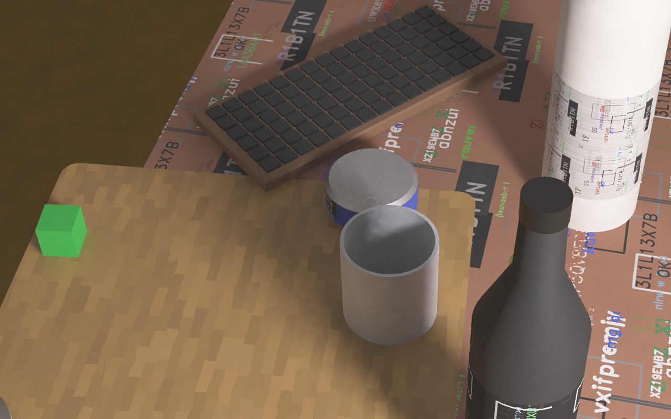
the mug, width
Roughly 7.7 centimeters
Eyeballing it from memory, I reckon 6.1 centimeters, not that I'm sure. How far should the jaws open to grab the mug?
Roughly 7.7 centimeters
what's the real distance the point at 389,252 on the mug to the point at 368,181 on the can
Roughly 8.5 centimeters
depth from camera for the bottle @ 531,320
Roughly 72.8 centimeters
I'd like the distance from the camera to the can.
Roughly 108.3 centimeters
